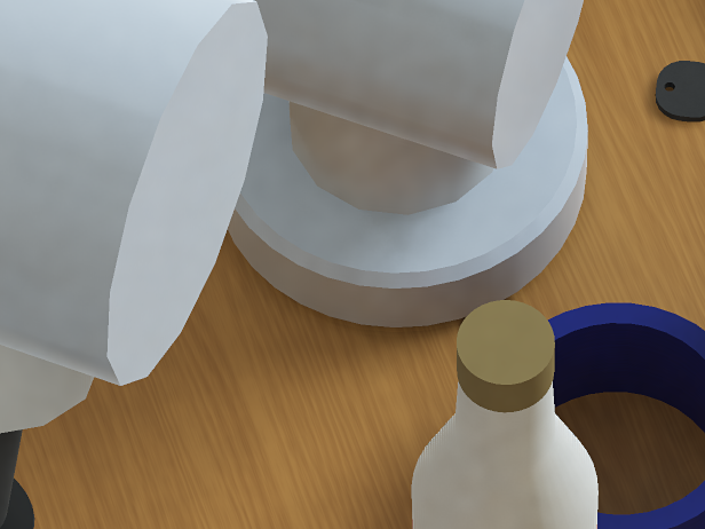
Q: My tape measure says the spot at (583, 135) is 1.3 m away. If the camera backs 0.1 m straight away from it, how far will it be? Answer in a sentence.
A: Going by the figure you gave, it's 1.4 m.
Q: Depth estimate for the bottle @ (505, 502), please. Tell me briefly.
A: 1.13 m from the camera.
